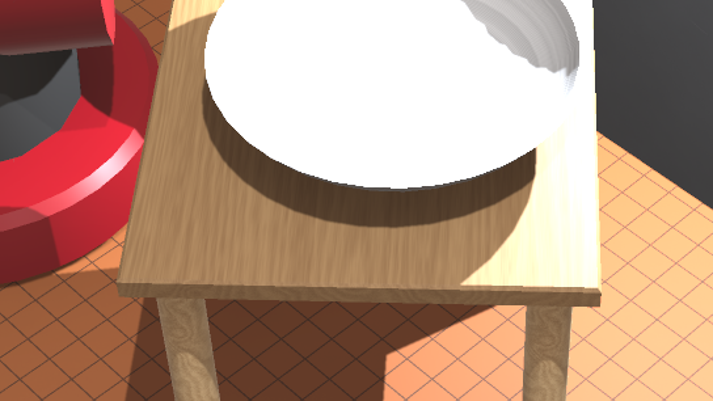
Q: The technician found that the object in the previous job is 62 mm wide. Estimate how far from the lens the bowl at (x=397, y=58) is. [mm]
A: 556 mm.
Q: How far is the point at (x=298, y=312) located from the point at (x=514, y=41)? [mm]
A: 165 mm.
